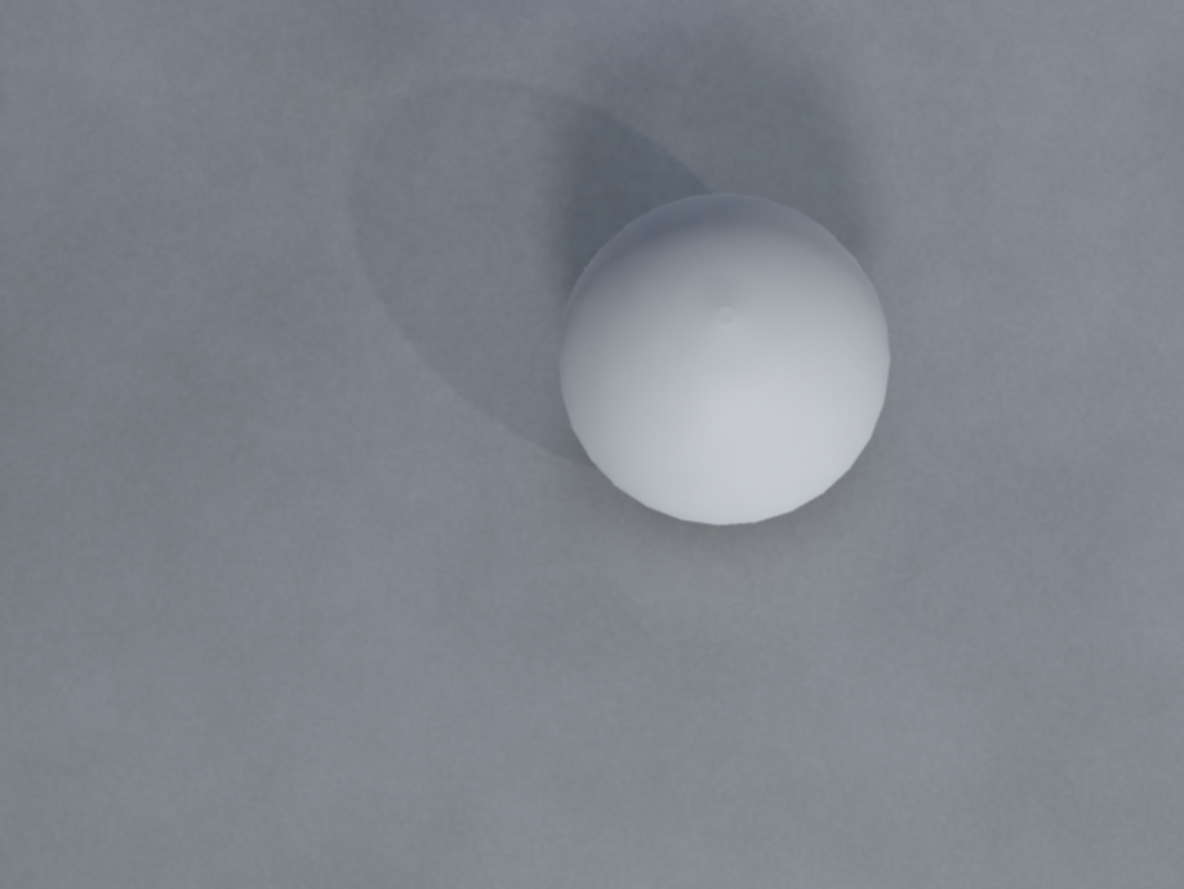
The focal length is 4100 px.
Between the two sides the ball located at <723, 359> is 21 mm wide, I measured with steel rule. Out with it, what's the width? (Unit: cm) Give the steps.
Physical size ≈ 2.1 cm, as given
Answer: 2.1 cm
